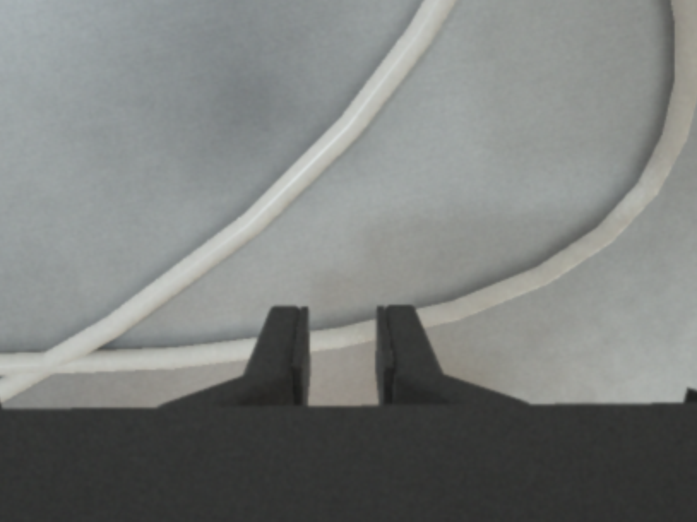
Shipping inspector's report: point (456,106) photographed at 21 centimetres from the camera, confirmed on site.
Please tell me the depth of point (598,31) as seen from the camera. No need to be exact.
21 centimetres.
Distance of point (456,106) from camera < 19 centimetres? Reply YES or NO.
NO.
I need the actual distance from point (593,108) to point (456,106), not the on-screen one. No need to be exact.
6 centimetres.
